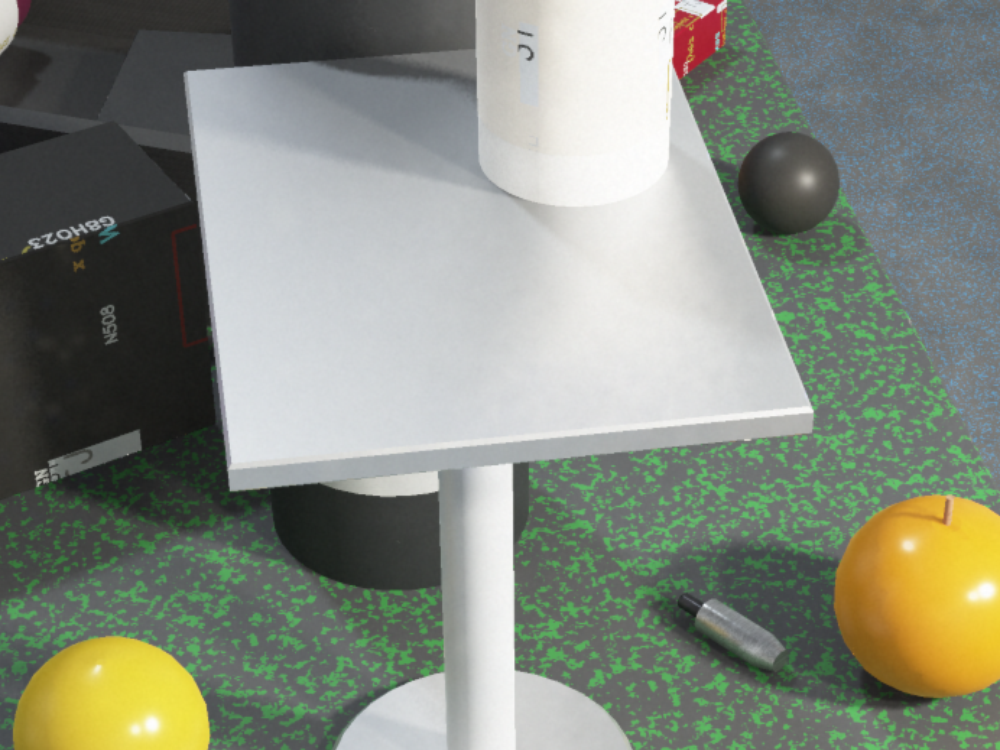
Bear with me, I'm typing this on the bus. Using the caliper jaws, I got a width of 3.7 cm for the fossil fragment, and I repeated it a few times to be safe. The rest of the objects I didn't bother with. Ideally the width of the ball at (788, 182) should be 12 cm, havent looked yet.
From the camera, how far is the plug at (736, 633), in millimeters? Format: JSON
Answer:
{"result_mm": 819}
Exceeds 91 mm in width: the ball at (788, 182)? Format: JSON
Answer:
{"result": false}
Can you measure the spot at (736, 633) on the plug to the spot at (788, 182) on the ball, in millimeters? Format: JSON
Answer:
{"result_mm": 240}
